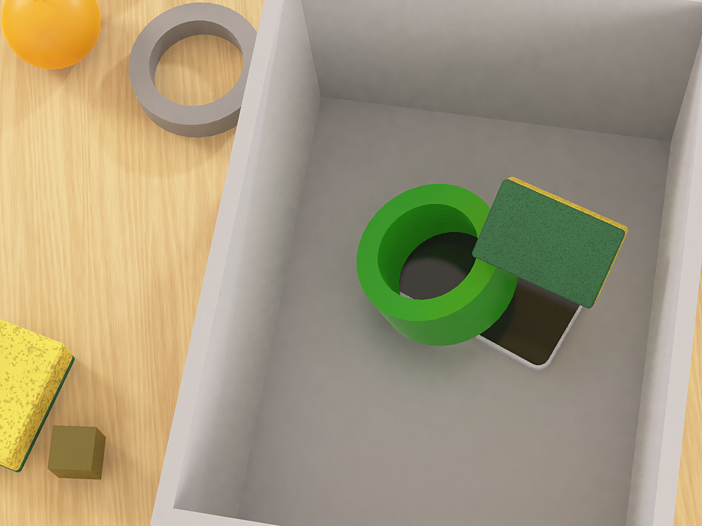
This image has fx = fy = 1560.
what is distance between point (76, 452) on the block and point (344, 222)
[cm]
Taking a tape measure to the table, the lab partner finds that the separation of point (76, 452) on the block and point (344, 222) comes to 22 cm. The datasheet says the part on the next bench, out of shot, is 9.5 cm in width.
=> The distance from point (76, 452) on the block to point (344, 222) is 22 centimetres.
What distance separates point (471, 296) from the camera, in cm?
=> Along the camera's viewing axis, point (471, 296) is 89.6 centimetres out.
